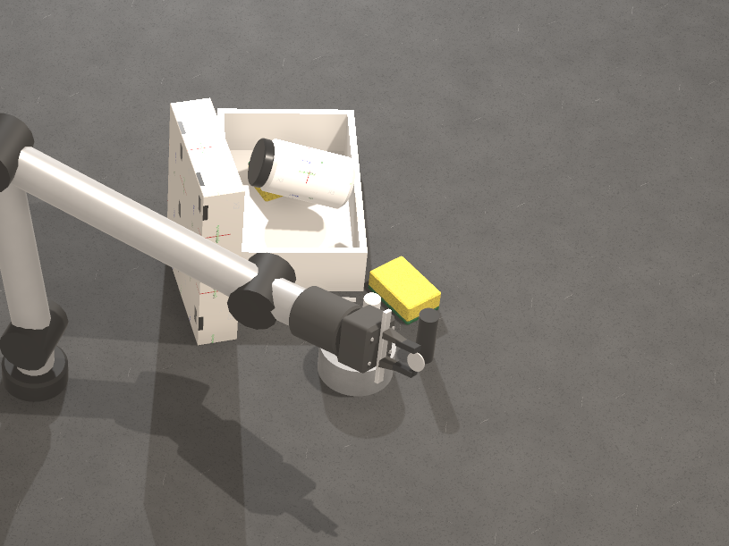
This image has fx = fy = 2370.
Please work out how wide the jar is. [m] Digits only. 0.07
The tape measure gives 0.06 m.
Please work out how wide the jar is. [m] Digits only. 0.06
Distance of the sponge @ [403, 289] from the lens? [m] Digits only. 2.63
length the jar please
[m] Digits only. 0.12
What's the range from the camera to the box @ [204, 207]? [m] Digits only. 2.45
